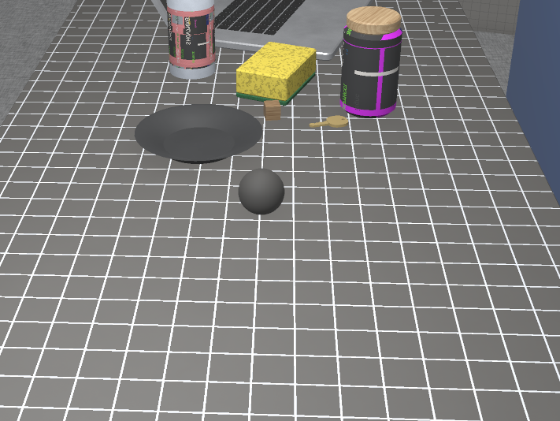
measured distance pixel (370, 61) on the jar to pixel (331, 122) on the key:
8.8 centimetres
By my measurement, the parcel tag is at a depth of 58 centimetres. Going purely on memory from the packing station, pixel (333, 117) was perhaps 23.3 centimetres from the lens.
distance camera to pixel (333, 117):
117 centimetres
